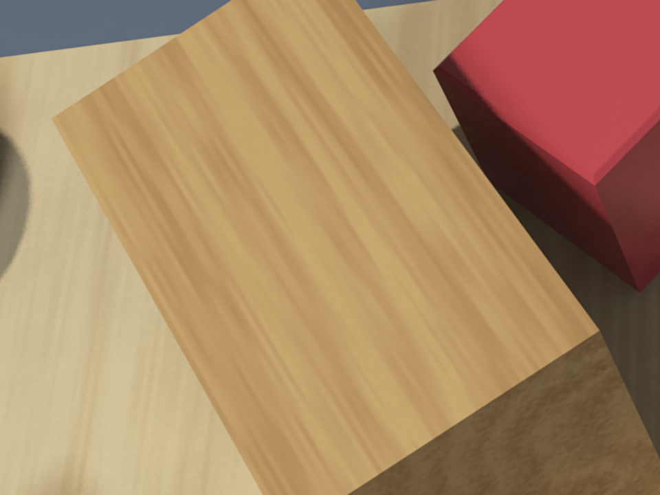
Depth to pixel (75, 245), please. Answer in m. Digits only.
0.458
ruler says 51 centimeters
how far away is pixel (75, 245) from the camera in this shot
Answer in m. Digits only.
0.51
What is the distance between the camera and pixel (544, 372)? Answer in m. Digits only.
0.36
